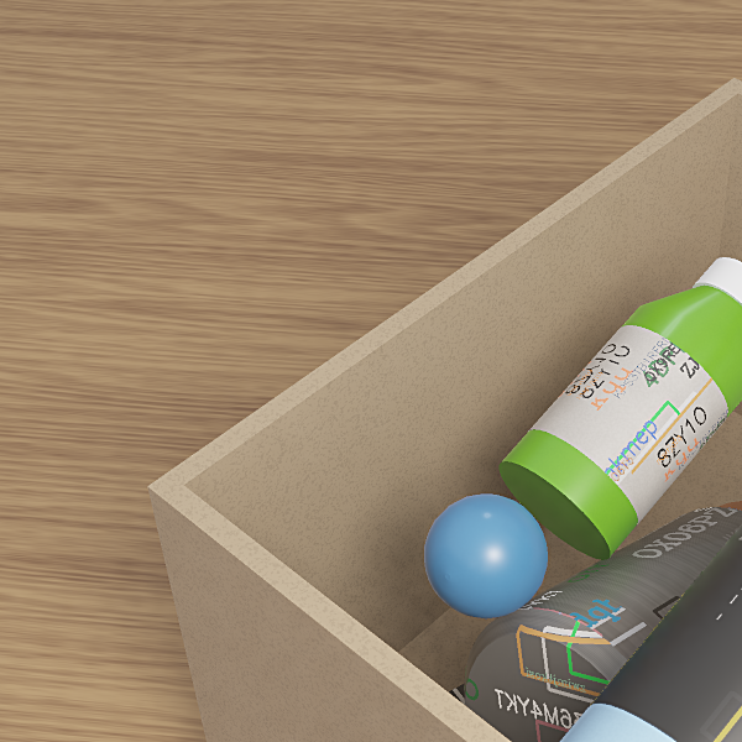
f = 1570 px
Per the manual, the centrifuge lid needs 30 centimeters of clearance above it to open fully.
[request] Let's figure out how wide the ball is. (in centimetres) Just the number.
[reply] 3.8
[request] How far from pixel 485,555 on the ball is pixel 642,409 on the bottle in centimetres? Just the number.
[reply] 7.9
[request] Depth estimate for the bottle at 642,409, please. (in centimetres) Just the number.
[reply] 52.6
